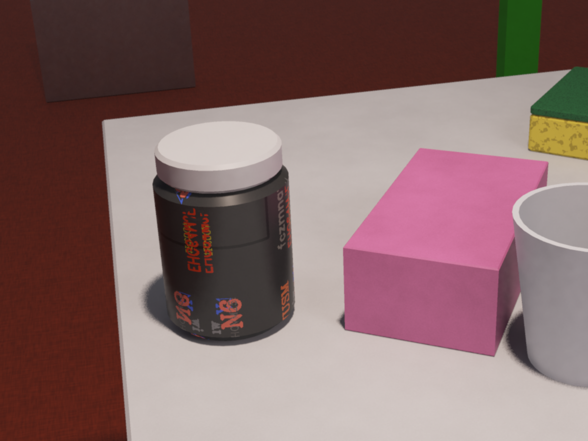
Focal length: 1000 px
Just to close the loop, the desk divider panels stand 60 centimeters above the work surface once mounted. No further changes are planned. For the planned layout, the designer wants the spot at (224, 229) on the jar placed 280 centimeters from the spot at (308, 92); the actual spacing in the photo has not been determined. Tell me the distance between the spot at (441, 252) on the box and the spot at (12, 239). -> roughly 172.5 centimeters
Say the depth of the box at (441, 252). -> roughly 49.9 centimeters
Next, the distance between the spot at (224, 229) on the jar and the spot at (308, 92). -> roughly 240.8 centimeters
